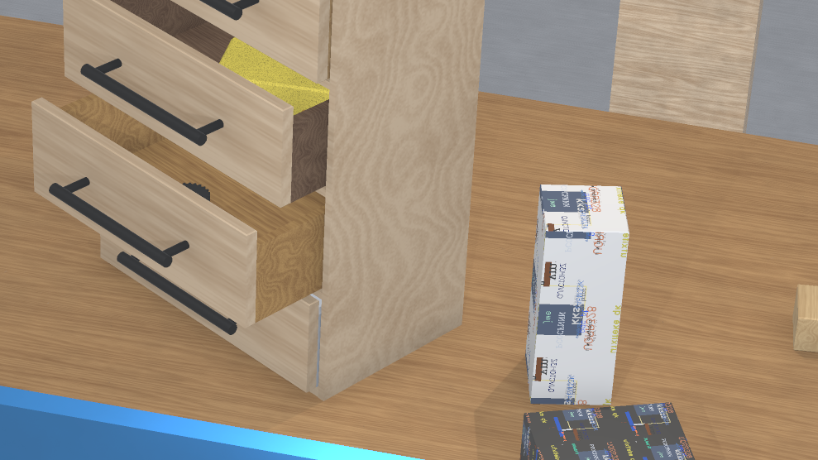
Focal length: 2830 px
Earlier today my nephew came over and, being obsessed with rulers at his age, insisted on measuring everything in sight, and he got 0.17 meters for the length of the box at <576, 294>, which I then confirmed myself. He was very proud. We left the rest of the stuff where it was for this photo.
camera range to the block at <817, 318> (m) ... 2.21
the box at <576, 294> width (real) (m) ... 0.07
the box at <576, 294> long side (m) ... 0.17
